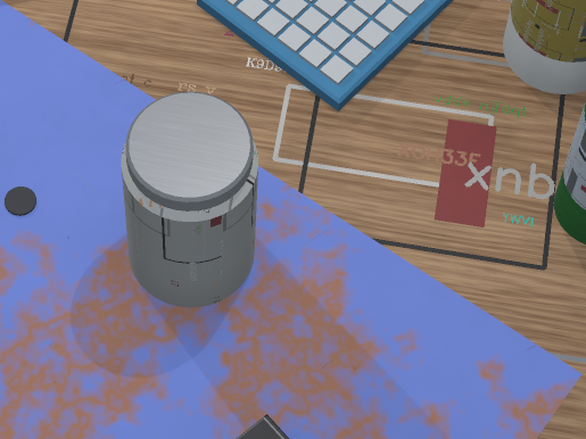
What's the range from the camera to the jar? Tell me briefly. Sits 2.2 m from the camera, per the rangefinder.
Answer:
From what you told me, 2.2 m.
